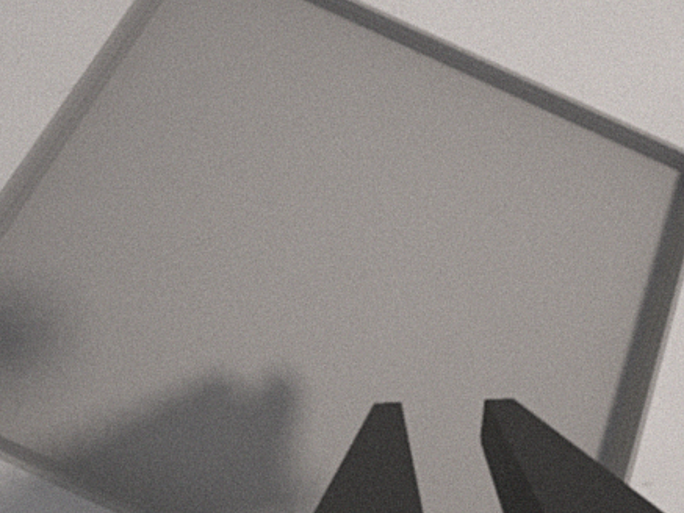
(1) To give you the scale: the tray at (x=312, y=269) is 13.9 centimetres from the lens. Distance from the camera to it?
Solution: It's 13.9 centimetres, as stated.
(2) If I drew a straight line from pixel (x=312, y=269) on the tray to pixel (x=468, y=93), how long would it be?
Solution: I get 8.5 centimetres.
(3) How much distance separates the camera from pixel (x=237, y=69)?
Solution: 15.5 centimetres from the camera.
